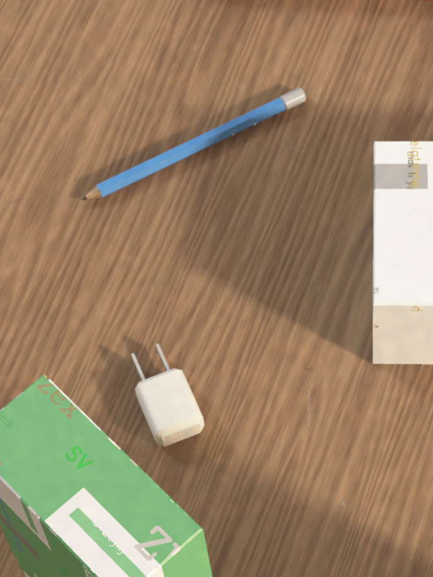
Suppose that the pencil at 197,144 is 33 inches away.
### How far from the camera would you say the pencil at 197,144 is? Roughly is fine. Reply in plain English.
No need to estimate: it's 33 inches.

